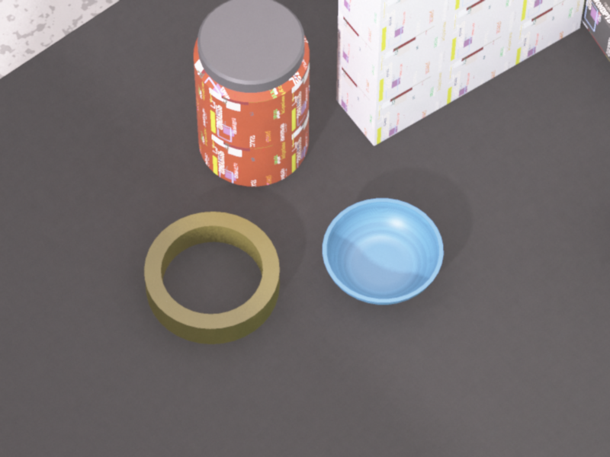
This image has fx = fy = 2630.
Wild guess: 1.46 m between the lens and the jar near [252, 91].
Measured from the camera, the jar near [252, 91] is 1.91 m away.
